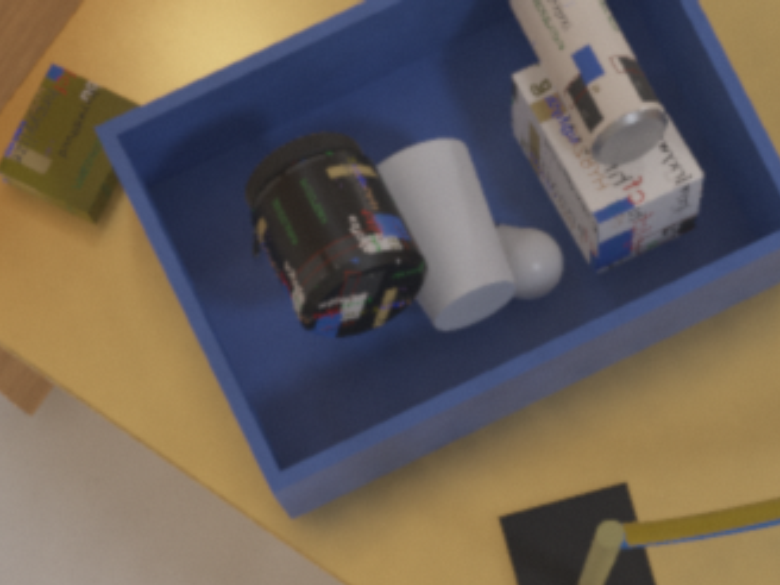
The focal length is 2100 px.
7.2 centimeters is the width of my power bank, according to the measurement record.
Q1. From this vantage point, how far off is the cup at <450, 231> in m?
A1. 1.33 metres

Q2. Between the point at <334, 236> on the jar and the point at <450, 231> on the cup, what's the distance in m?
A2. 0.1 metres

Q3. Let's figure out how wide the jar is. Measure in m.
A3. 0.08 metres

